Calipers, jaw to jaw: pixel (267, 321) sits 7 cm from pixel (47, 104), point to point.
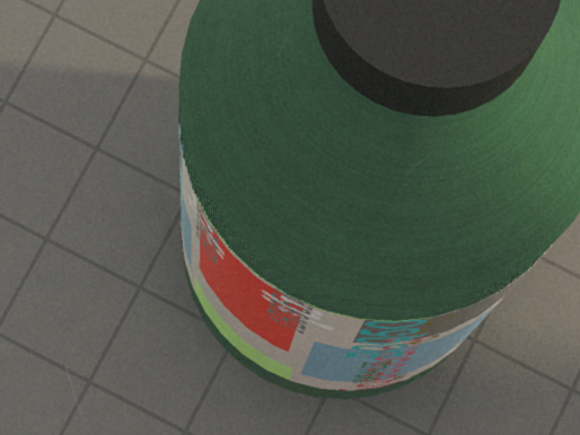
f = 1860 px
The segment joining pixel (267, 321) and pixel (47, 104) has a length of 7 cm.
